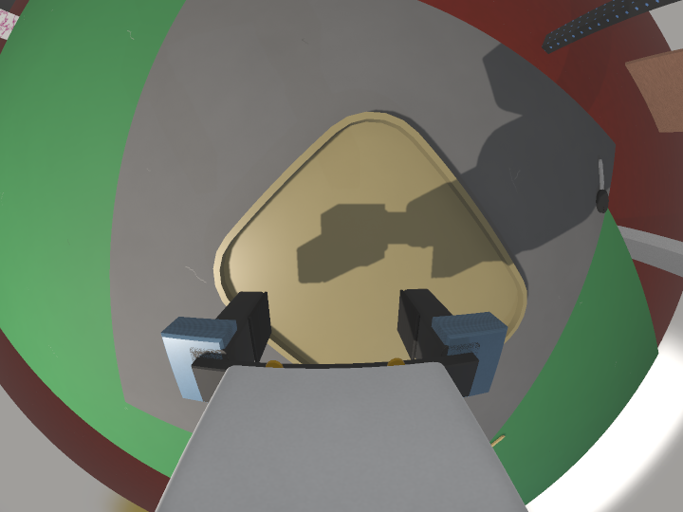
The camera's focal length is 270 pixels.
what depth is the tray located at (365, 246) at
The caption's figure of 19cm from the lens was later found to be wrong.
About 16cm.
